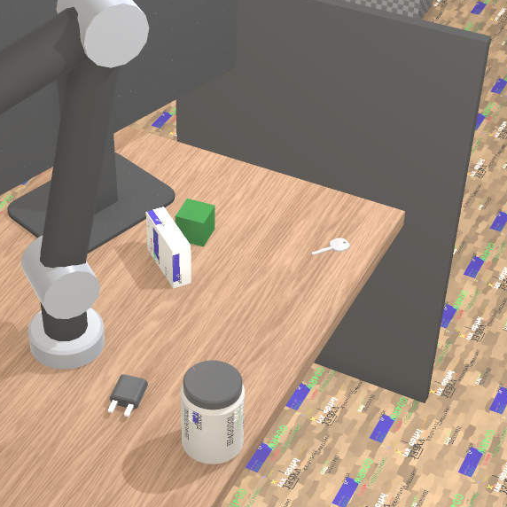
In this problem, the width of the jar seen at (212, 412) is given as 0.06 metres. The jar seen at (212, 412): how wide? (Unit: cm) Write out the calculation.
Actual span = 6.0 cm (as stated)
There's nothing to calculate: the width is 6.0 cm.
